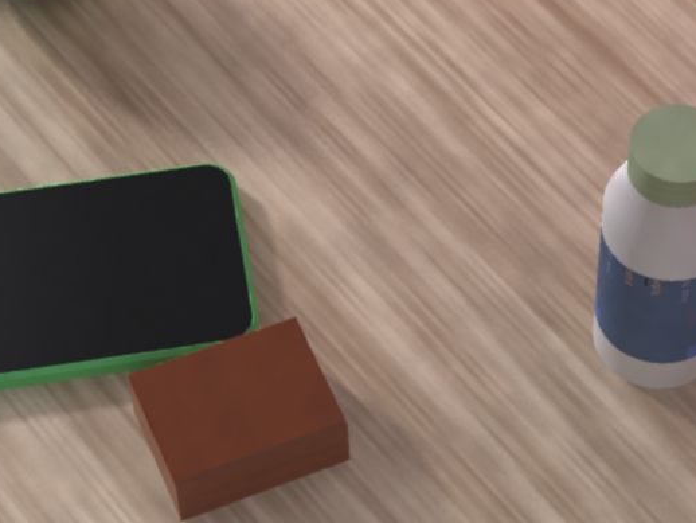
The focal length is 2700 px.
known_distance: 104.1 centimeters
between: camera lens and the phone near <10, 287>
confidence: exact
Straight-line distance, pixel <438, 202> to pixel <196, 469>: 16.6 centimeters.
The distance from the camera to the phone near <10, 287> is 104.1 centimeters.
